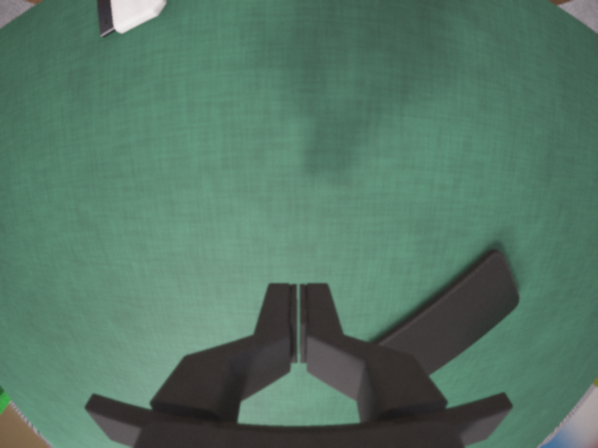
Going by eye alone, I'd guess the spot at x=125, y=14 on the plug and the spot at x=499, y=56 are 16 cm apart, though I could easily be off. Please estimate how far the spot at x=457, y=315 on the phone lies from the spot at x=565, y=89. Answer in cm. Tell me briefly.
I'd say 18.9 cm.
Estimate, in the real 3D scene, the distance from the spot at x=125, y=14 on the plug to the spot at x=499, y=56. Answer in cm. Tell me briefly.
21.8 cm
